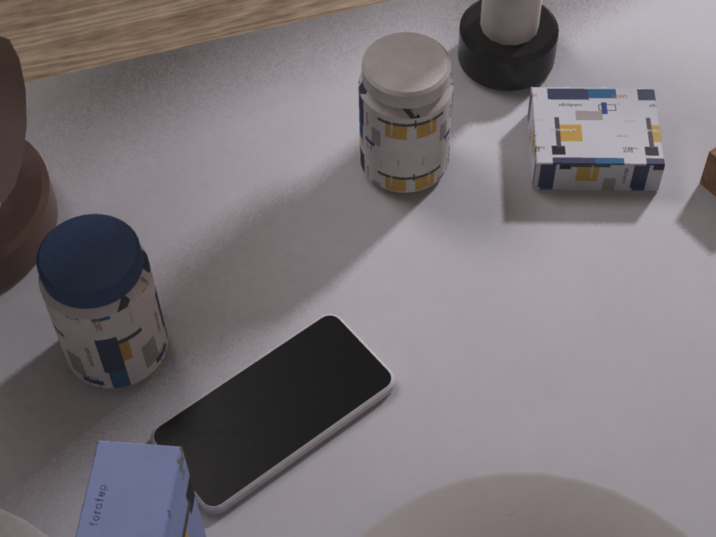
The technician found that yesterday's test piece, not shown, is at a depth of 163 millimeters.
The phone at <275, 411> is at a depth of 791 millimeters.
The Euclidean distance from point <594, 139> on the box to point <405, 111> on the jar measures 143 millimeters.
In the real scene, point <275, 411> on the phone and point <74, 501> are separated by 129 millimeters, point to point.
